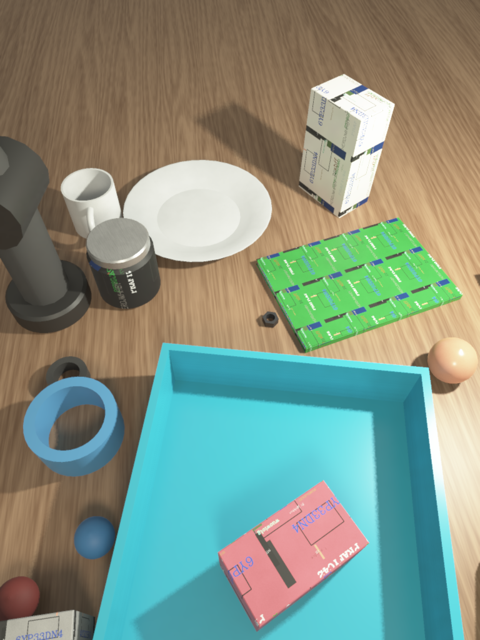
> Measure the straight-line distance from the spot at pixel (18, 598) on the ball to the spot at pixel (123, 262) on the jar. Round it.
Approximately 0.37 m
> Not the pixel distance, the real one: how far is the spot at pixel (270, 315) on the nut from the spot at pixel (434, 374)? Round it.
Approximately 0.22 m
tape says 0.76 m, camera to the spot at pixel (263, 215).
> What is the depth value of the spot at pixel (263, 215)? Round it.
0.76 m
